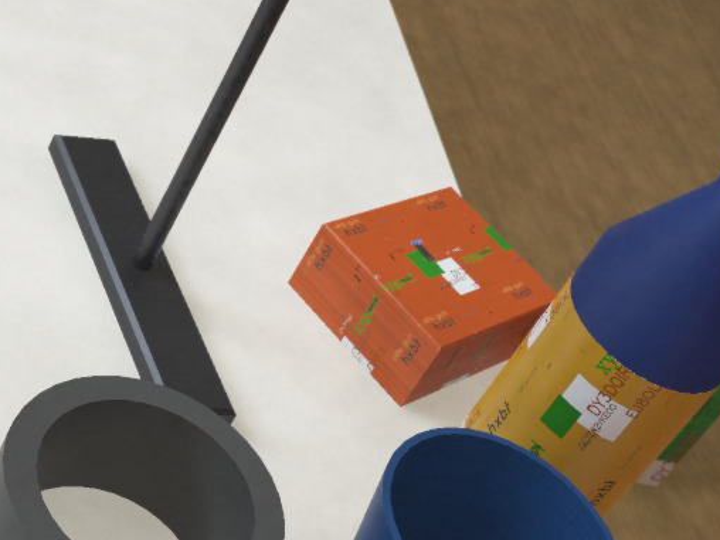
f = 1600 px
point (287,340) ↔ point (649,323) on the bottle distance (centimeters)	18.7
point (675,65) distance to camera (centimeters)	321.1
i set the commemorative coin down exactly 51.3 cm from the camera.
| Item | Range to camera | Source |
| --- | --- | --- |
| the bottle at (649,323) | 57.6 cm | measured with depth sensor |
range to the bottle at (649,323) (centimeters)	57.6
